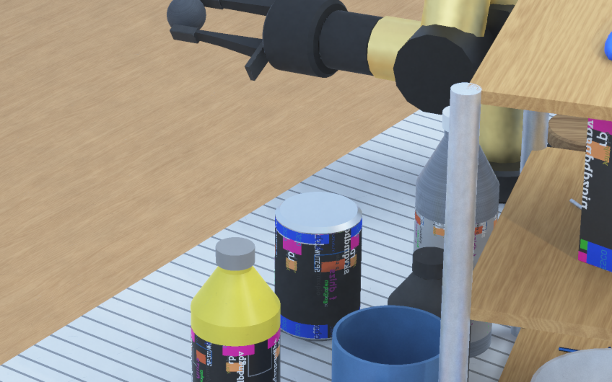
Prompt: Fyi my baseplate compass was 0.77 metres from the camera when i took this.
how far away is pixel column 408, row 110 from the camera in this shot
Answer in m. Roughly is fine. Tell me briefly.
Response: Its depth is about 3.9 metres.

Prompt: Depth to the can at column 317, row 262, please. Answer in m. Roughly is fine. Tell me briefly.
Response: The camera is 1.8 metres from the can at column 317, row 262.

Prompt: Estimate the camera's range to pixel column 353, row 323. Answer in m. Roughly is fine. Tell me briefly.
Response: Around 1.7 metres.

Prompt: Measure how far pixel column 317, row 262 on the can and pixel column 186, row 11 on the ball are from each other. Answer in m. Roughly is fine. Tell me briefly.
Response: 0.4 metres or so.

